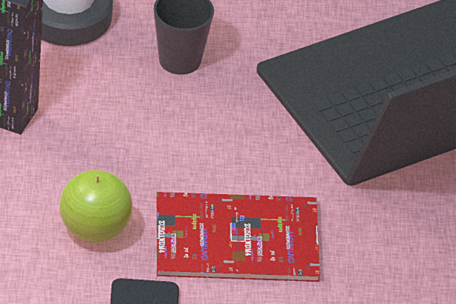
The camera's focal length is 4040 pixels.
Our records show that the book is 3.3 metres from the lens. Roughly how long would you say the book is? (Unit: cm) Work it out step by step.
Distance from the camera = 330.0 cm (given)
Edges: (157, 234), (318, 239)
Apparent span = √((318 - 157)² + (239 - 234)²) = 161 px
Real span = distance from the camera × apparent span / focal length = 330.0 × 161 / 4040 = 13.2 cm
